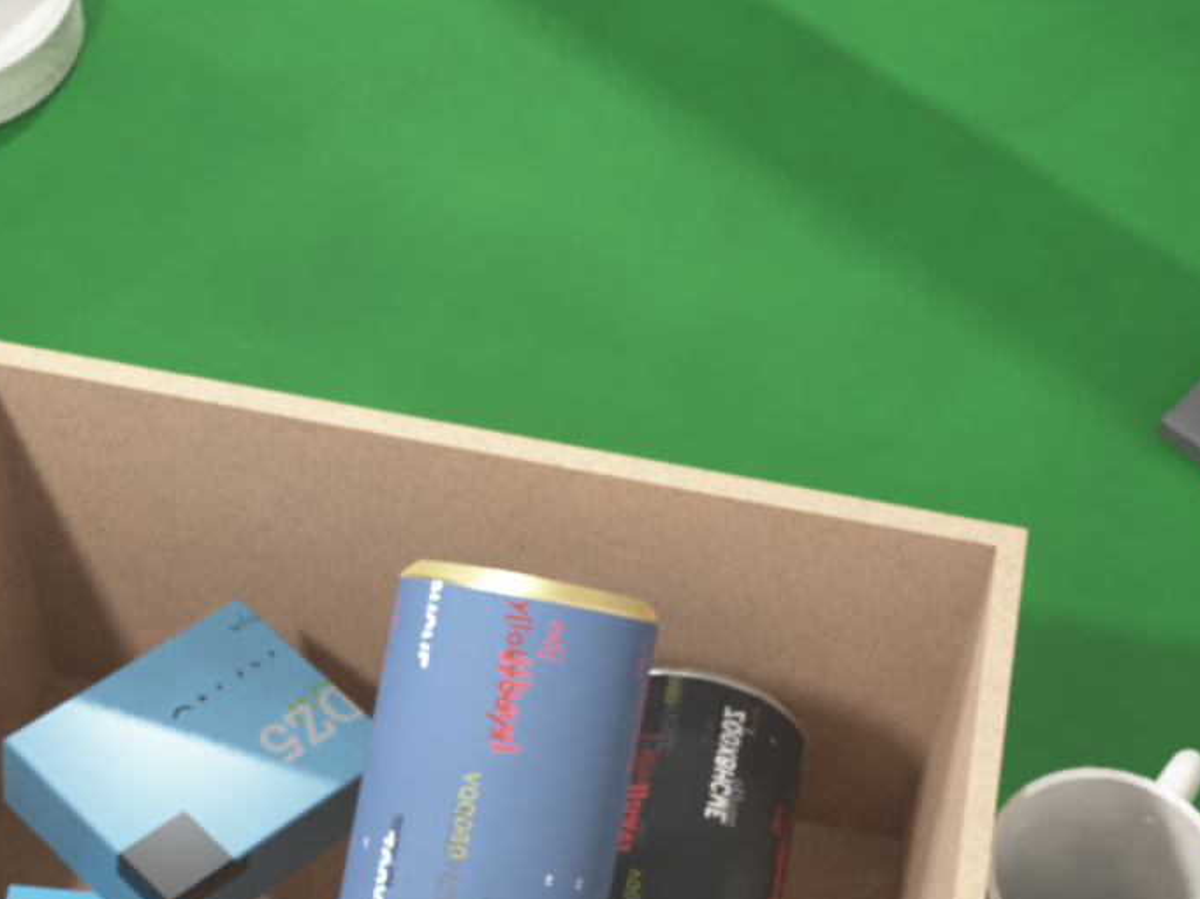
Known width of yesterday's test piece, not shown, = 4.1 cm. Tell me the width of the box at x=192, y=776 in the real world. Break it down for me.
Depth ≈ 70.7 cm
Edge pixels: (67, 863), (329, 681)
Span in pixels = √((329 − 67)² + (863 − 681)²) = 319 px
Focal length ≈ 2500 px
Real span = depth × span in pixels ÷ focal length = 70.7 × 319 ÷ 2500 = 9.0 cm
